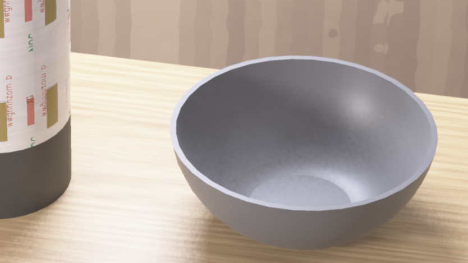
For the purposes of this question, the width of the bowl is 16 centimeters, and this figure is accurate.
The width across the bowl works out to 16 centimeters.
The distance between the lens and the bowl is 171 centimeters.
